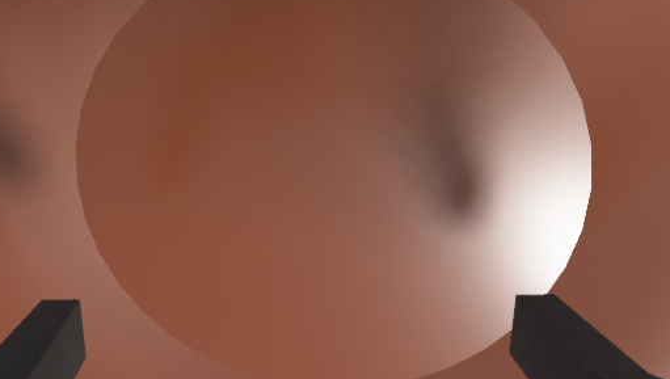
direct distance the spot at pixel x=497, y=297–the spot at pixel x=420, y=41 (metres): 0.072
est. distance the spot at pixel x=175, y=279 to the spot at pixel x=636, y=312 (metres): 0.118
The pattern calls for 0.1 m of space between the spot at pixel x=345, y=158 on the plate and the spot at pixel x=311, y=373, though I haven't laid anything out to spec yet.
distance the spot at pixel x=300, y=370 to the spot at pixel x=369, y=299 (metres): 0.034
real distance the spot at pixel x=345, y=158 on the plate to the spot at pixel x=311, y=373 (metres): 0.071
